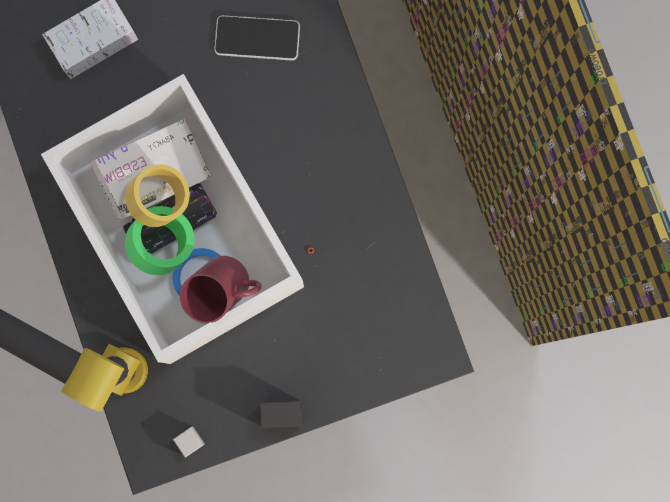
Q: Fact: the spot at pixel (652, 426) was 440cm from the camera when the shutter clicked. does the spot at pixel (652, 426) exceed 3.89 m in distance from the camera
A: yes
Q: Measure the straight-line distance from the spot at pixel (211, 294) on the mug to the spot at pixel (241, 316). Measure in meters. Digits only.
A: 0.12
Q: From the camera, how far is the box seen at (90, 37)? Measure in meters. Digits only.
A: 3.19
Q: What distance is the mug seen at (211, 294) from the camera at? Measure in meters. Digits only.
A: 3.12
